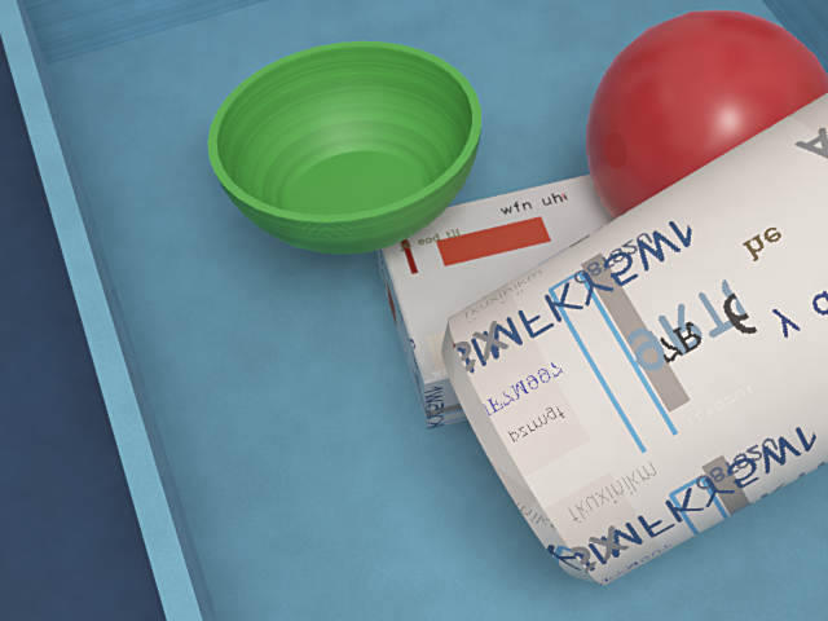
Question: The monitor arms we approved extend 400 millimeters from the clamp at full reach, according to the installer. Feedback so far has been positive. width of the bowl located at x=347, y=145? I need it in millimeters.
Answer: 87

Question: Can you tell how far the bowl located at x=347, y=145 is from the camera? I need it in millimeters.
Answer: 462

